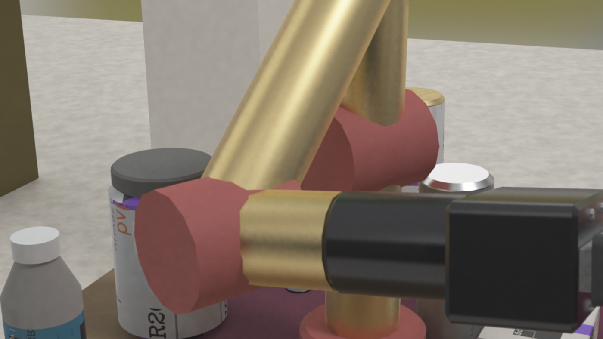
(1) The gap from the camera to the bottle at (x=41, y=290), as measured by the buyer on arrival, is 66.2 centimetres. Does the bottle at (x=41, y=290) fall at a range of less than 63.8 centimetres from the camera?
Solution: no
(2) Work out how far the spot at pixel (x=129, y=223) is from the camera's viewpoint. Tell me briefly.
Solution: 77.9 centimetres from the camera.
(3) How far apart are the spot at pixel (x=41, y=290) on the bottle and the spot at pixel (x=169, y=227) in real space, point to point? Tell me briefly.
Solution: I get 15.3 centimetres.
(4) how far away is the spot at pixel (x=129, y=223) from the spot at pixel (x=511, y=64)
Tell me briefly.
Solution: 464.2 centimetres
